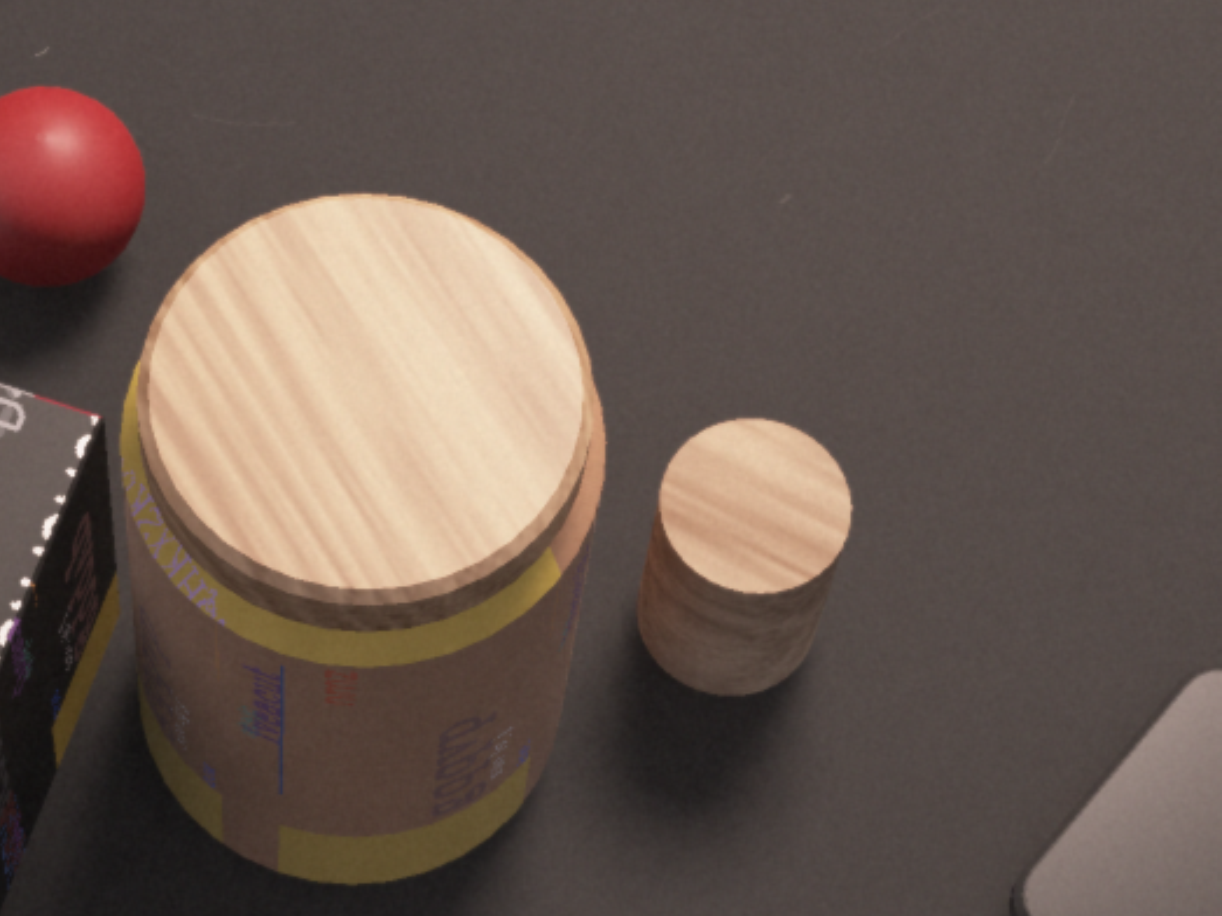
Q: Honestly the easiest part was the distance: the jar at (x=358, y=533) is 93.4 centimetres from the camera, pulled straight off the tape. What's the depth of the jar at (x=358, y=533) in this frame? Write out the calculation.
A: Distance ~ 93.4 cm (your figure)
There's nothing to calculate: the depth is 93.4 cm.
